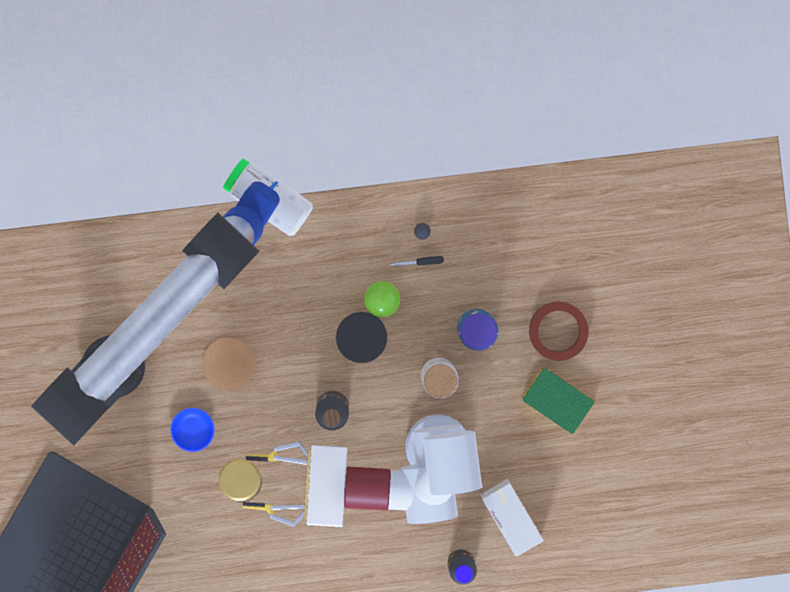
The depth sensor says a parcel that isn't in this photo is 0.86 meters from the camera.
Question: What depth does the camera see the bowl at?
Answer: 5.28 meters

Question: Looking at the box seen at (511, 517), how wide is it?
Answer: 0.06 meters

